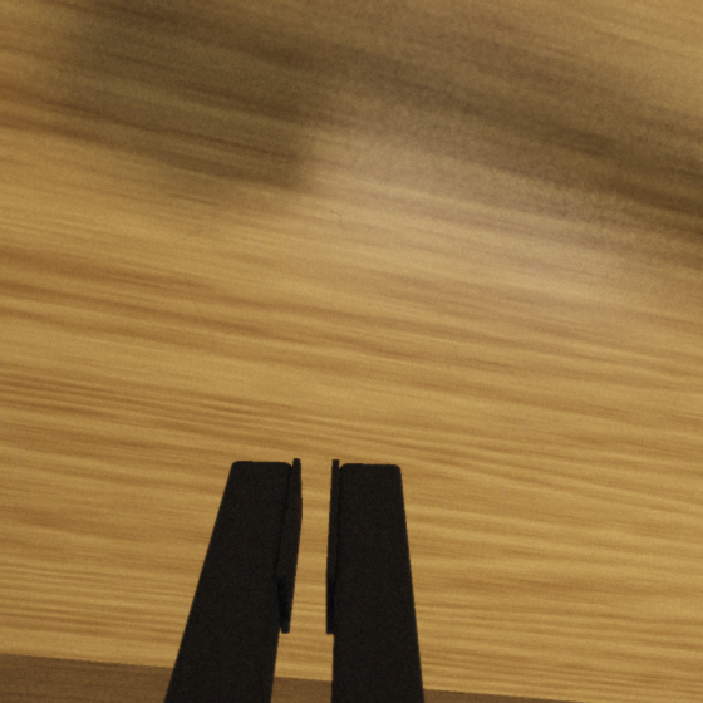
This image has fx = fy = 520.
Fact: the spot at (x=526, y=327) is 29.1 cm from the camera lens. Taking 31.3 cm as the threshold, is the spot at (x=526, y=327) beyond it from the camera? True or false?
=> False.
